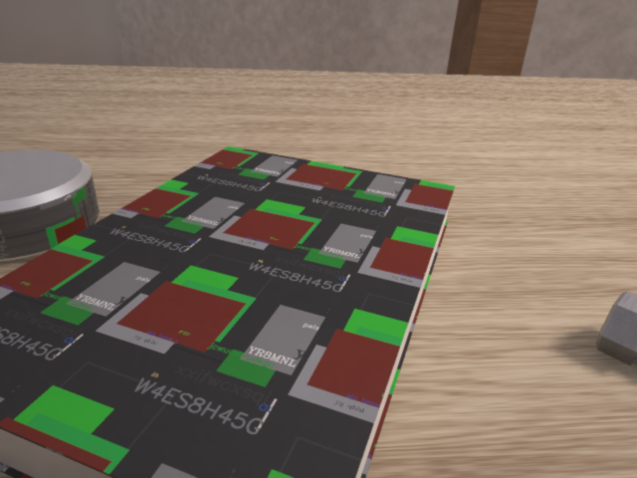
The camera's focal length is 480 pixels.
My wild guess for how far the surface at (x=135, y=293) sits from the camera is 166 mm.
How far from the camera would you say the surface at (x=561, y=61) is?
approx. 2105 mm

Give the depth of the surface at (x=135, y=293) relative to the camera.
approx. 194 mm

